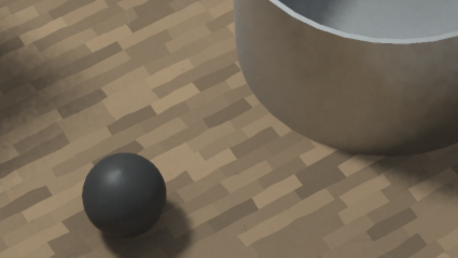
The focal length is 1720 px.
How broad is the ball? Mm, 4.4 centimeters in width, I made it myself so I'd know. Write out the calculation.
Actual size = 4.4 cm, as given
There's nothing to calculate: the width is 4.4 cm.
